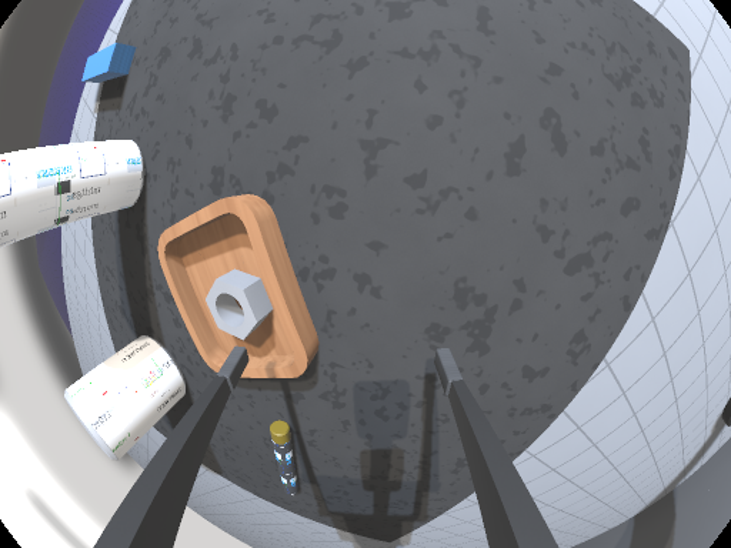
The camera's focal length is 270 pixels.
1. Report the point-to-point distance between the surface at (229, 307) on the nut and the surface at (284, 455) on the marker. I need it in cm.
13.8 centimeters
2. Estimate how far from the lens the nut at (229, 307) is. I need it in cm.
14.6 centimeters
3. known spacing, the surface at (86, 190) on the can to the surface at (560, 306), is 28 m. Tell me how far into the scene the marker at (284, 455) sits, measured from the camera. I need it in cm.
18.6 centimeters
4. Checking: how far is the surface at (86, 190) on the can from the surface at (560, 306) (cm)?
That 28 m doesn't fit this picture. I'd estimate 27.6 centimeters.
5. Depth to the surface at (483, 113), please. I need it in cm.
9.5 centimeters
